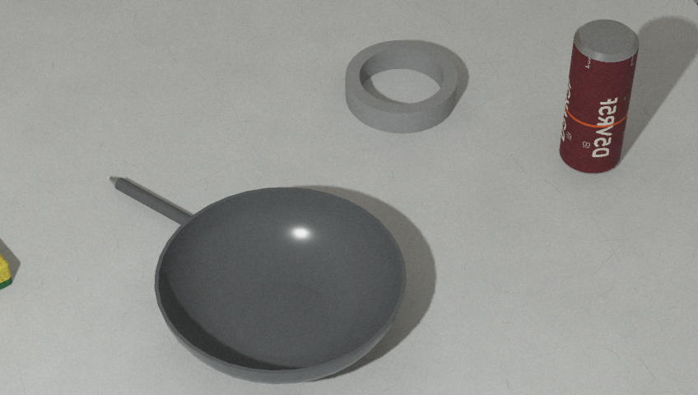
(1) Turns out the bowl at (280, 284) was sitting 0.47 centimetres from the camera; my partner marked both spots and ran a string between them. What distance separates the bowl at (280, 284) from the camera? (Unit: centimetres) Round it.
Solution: About 128 centimetres, going by the photo. Is 0.47 centimetres a typo?
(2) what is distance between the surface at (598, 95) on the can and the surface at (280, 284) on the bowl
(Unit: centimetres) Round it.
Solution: 30 centimetres.
